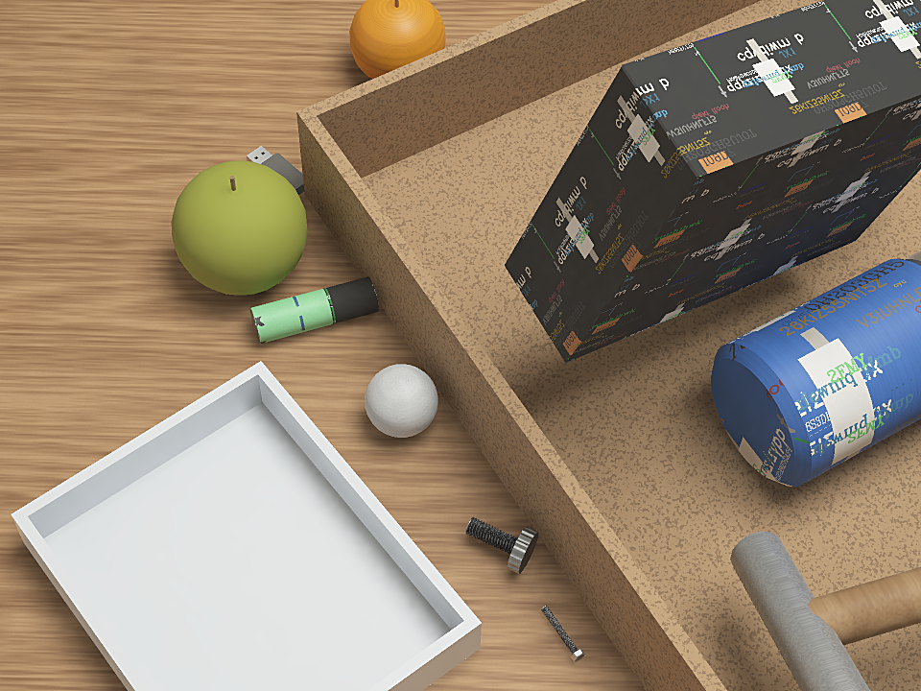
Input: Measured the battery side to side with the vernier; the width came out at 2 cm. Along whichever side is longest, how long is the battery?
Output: around 7.1 cm
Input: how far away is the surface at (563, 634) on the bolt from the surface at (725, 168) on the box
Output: around 27 cm
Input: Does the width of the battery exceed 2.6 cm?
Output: no
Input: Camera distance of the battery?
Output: around 93.6 cm
